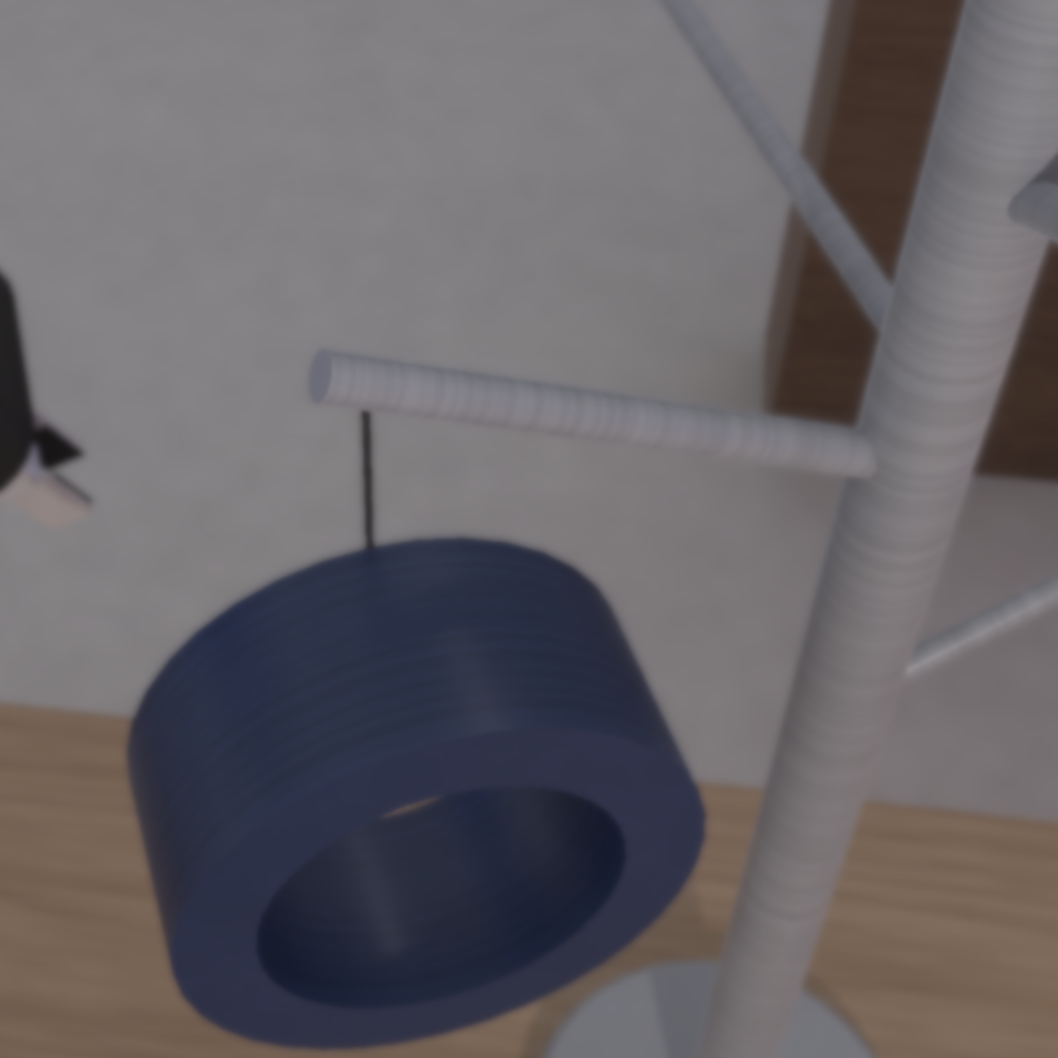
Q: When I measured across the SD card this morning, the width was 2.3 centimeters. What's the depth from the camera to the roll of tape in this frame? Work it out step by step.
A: Real span ≈ 10.2 cm
Edge pixels: (154, 890), (651, 692)
Span in pixels = √((651 − 154)² + (890 − 692)²) = 535 px
Focal length ≈ 1820 px
Distance = focal length × real span ÷ span in pixels = 1820 × 10.2 ÷ 535 = 34.7 cm
